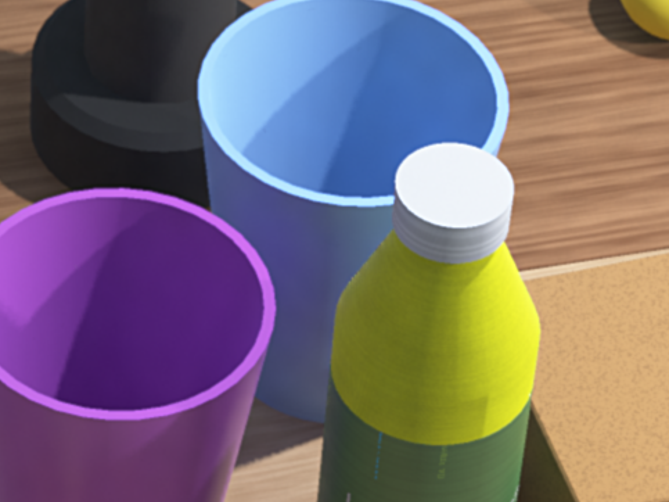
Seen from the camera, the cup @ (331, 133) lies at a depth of 50.7 inches.
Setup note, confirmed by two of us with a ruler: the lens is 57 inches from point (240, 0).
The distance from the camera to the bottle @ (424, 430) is 47.9 inches.
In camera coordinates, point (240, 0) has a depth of 57 inches.
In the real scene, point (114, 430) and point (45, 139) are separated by 8.4 inches, point to point.
